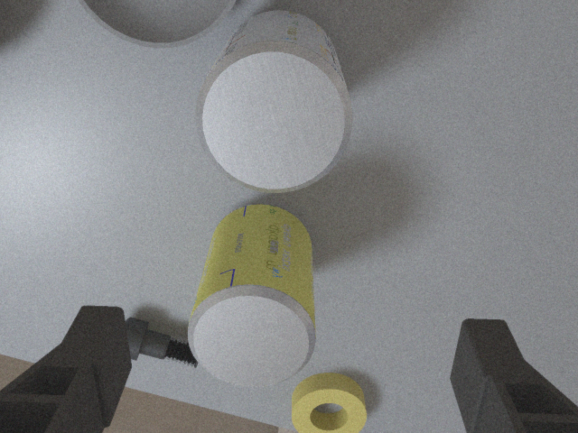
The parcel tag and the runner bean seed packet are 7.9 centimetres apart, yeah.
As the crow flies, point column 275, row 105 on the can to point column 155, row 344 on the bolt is 25.1 centimetres.
